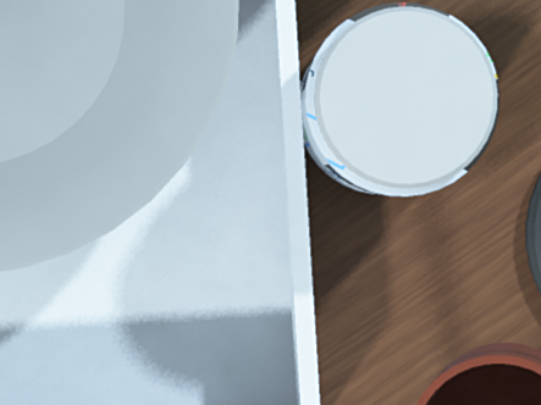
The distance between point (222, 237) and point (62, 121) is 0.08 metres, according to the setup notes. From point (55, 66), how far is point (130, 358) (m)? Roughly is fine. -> Roughly 0.11 metres.
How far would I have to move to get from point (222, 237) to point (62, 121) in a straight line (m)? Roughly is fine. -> 0.08 metres.
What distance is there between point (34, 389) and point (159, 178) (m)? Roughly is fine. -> Roughly 0.11 metres.
